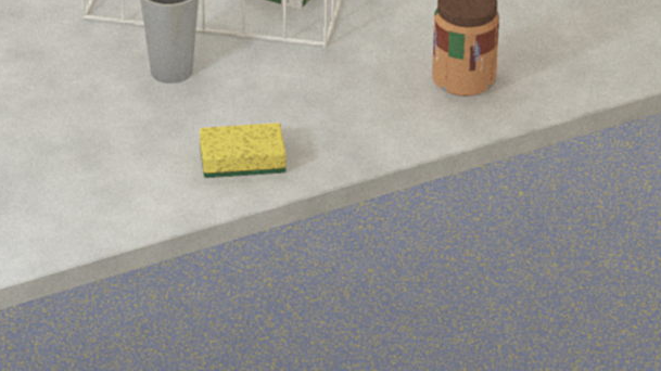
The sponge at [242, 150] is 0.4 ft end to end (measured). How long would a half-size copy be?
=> 0.2 ft
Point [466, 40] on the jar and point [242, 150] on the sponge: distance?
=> 1.3 ft
